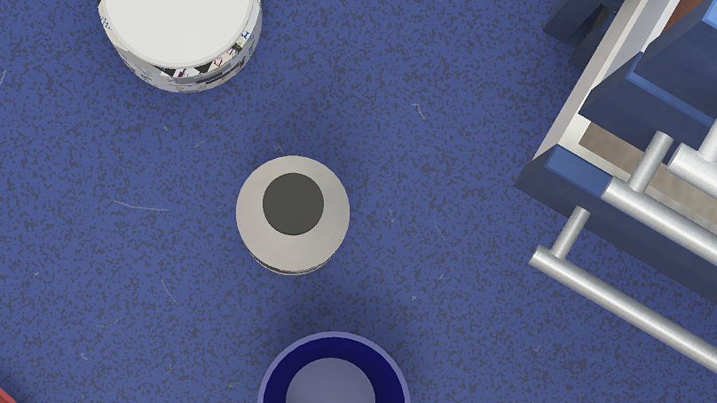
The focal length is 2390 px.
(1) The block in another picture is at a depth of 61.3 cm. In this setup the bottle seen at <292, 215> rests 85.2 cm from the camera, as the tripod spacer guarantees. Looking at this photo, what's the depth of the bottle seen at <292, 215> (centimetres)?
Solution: 85.2 cm
